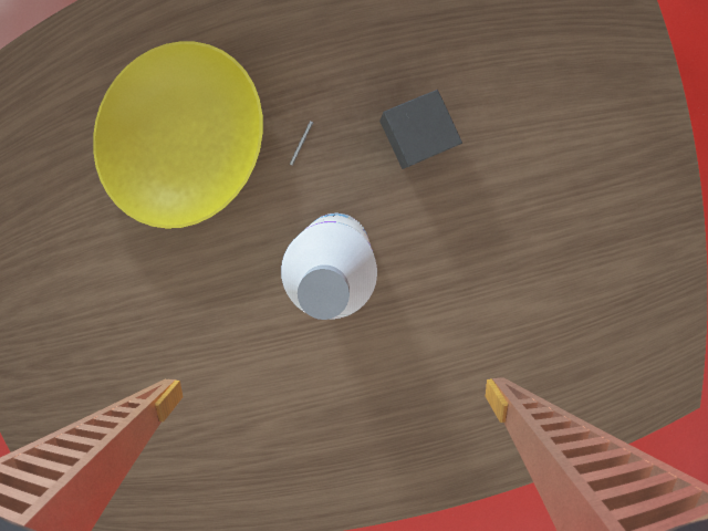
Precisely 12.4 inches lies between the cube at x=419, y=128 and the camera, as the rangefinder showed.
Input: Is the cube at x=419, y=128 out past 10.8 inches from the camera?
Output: Yes
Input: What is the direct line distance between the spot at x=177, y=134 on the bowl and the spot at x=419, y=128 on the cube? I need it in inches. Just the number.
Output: 8.7
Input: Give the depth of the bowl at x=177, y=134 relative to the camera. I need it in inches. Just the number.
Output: 14
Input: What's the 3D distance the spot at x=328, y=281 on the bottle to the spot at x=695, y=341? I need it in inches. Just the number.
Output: 19.4
